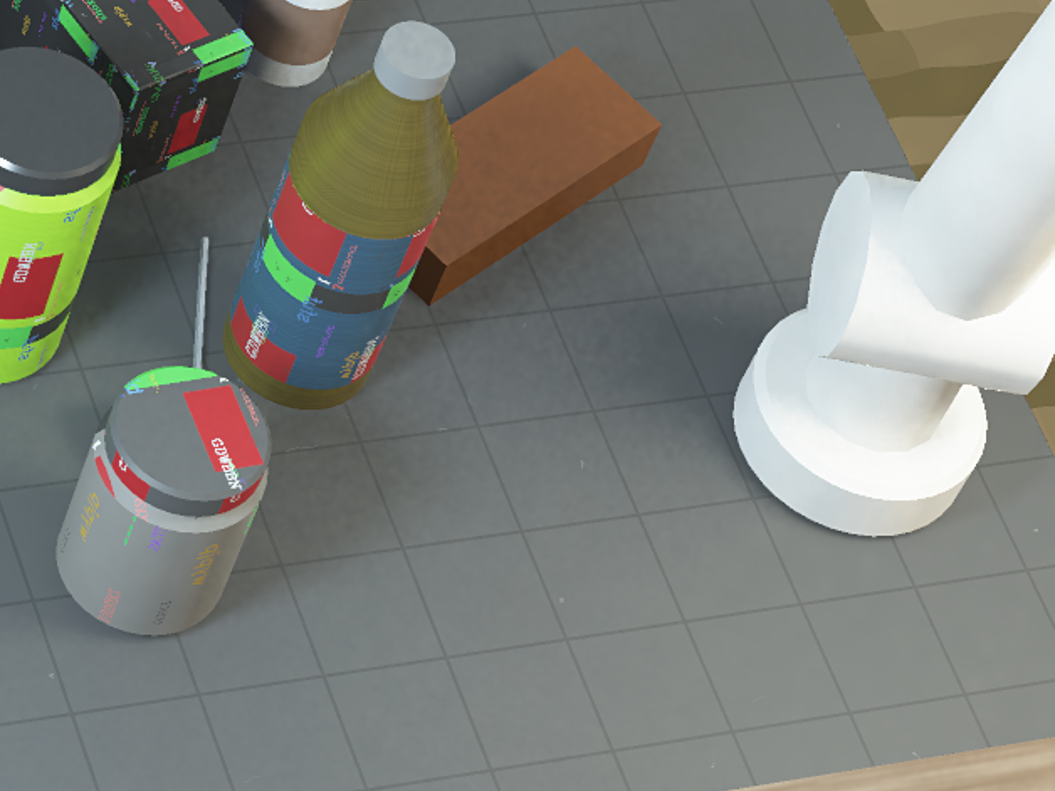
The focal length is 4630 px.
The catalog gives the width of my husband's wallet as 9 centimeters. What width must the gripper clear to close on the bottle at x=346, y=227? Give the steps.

Depth ~ 188.8 cm
Opposite edges: (278, 184), (425, 243)
Size in the image = sqrt((425 - 278)**2 + (243 - 184)**2) = 158 px
Real size = depth * size in the image / focal length = 188.8 * 158 / 4630 = 6.4 cm
